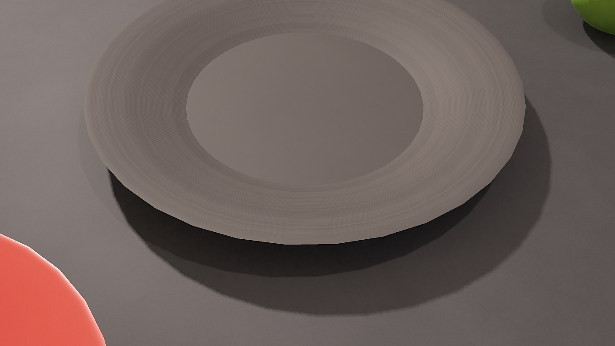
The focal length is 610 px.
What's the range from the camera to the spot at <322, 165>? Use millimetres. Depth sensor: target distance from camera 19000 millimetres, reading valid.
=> I think there's been a mix-up: it looks like 270 millimetres, not 19000 millimetres.
